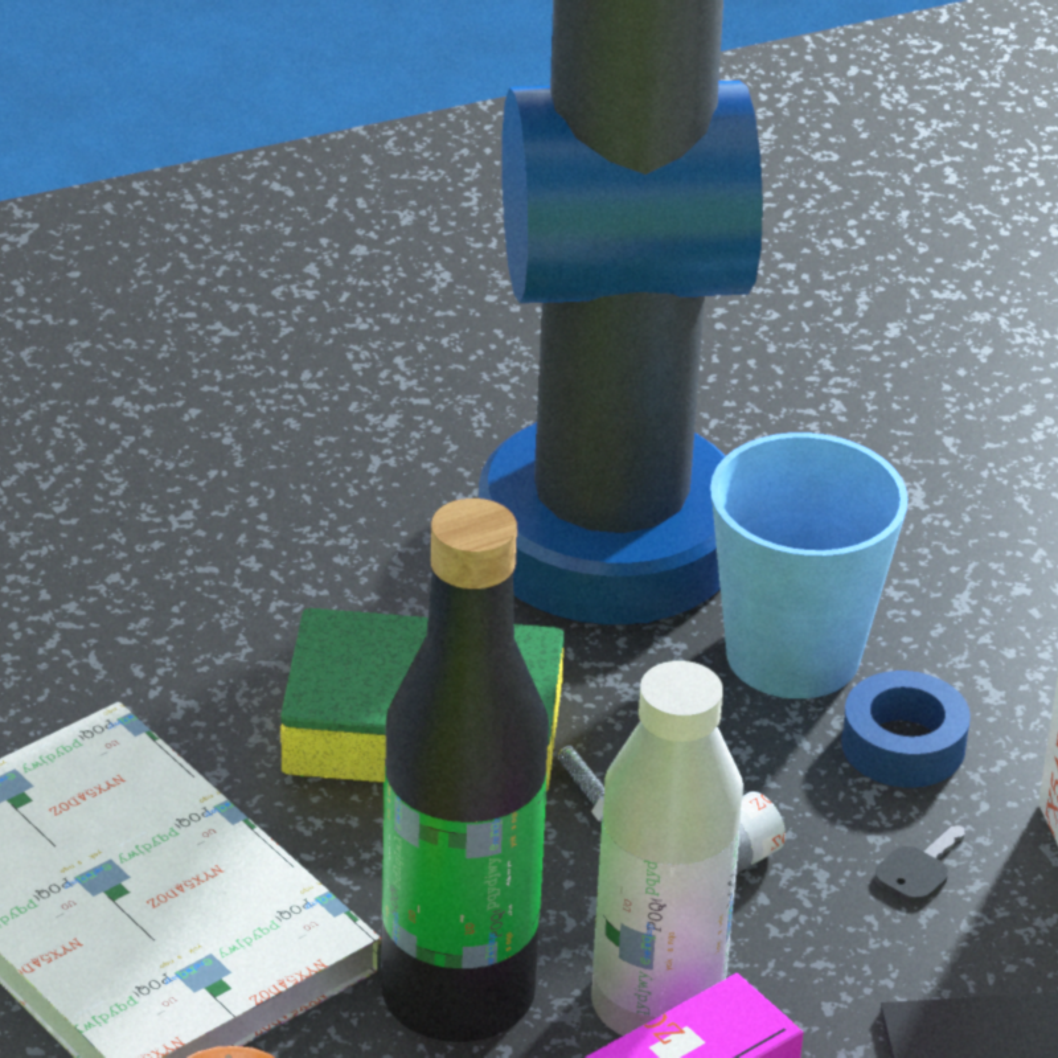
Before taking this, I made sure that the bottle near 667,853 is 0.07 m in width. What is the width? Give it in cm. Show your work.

True span = 7.0 cm, as given
There's nothing to calculate: the width is 7.0 cm.
